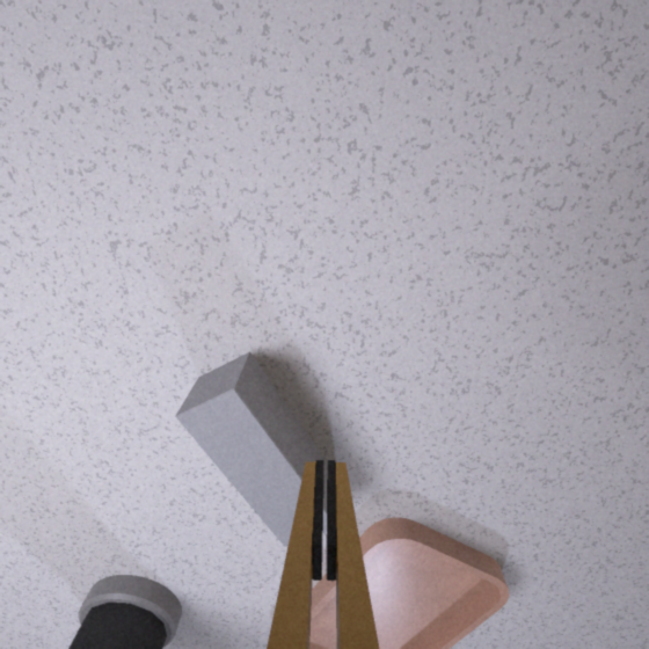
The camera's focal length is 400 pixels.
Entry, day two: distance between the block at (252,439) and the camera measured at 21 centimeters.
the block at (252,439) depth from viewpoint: 21 centimeters
